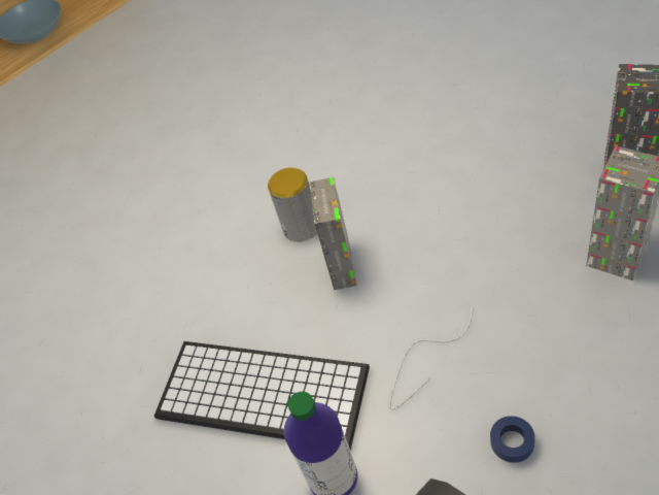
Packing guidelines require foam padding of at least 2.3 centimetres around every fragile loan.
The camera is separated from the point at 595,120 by 134.5 centimetres.
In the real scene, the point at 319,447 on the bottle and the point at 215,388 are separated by 28.8 centimetres, point to point.
